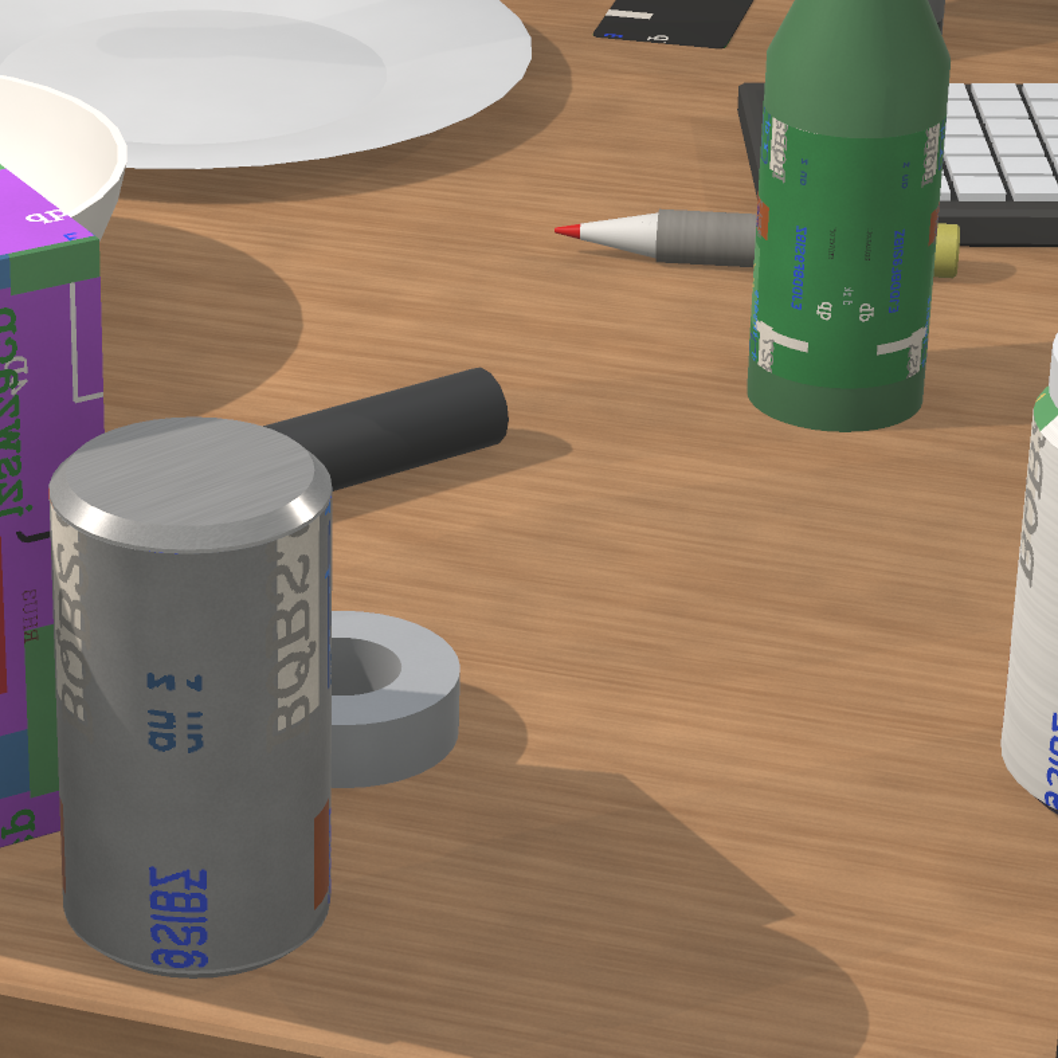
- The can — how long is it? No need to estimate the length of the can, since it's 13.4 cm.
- The true length of the can, not its pixel size, is 13.4 cm.
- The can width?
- Edge to edge, the can spans 6.5 cm.
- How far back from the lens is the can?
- The can has a depth from the camera of 86.1 cm.
